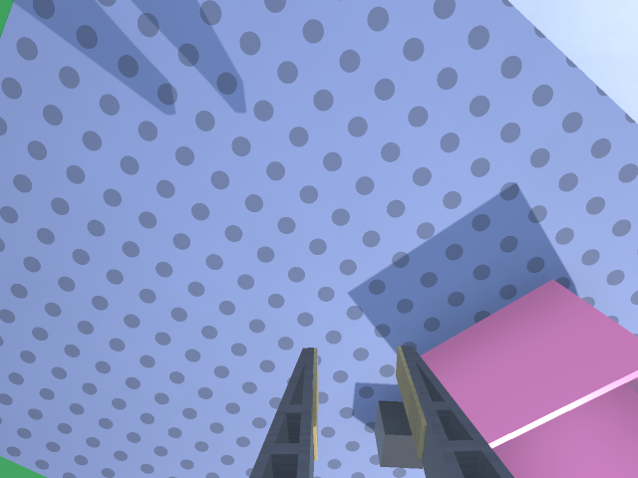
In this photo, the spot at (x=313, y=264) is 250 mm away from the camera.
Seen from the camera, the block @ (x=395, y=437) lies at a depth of 258 mm.
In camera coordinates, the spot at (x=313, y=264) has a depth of 250 mm.
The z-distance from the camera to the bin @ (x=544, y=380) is 196 mm.
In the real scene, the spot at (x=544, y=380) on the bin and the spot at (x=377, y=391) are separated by 129 mm, point to point.
